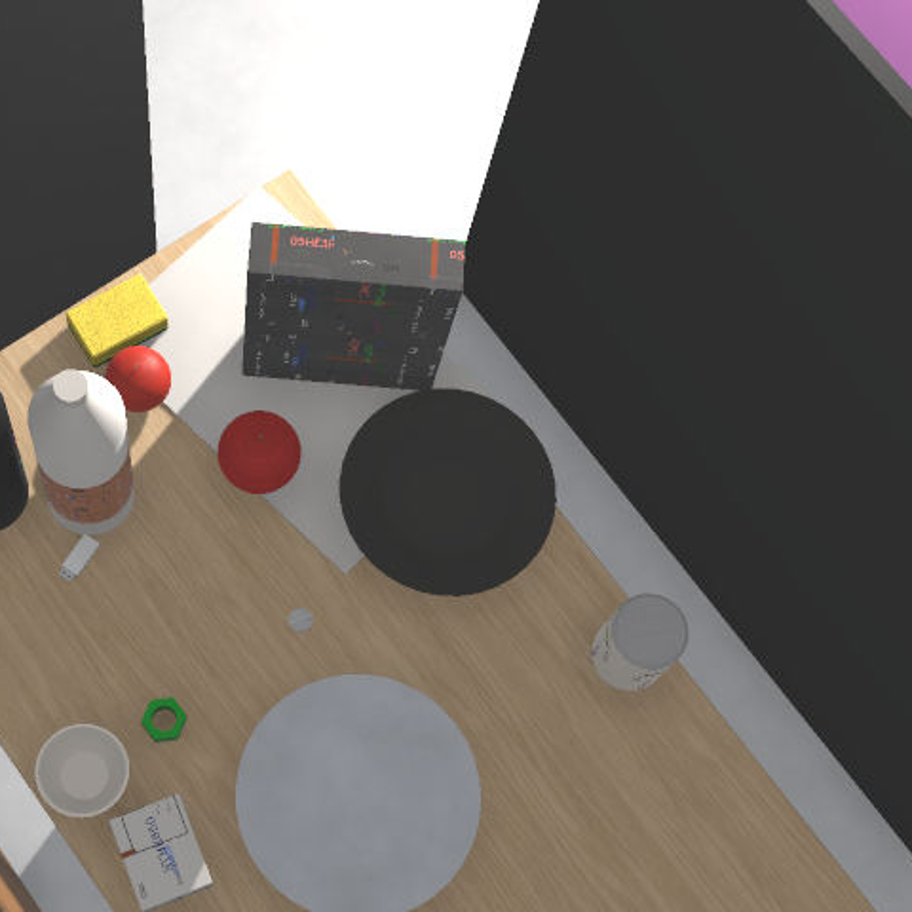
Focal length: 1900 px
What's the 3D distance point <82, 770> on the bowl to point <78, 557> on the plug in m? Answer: 0.21 metres.
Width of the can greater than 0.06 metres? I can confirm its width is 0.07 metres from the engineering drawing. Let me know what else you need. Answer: Yes.
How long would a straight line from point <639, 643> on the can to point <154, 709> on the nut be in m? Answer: 0.48 metres.
